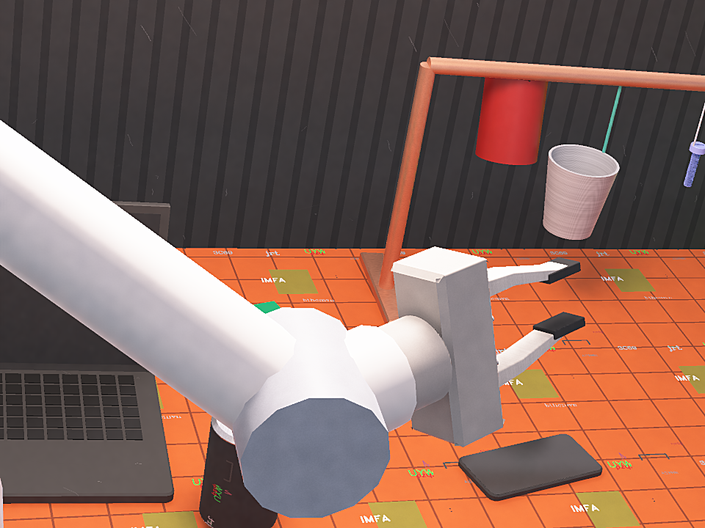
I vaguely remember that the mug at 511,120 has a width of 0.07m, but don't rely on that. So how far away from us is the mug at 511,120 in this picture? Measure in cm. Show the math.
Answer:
Physical span: about 7.0 cm
Endpoints: (480, 116), (541, 124)
Apparent span = sqrt((541 - 480)^2 + (124 - 116)^2) = 62 px
Focal length: about 1630 px
Depth = focal length * physical span / apparent span = 1630 * 7.0 / 62 = 184.0 cm
